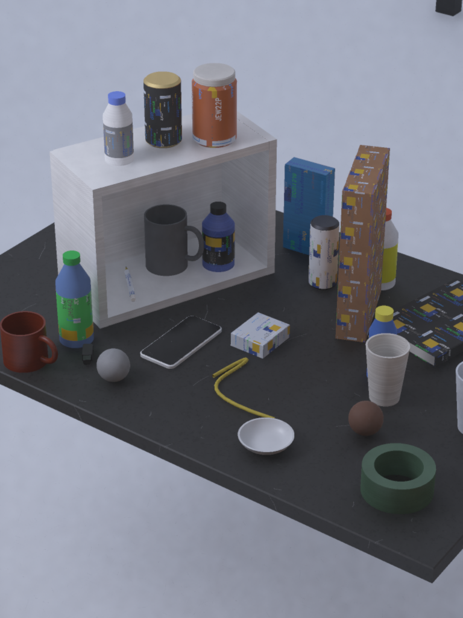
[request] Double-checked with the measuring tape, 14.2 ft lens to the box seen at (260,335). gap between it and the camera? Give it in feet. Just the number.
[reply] 14.2
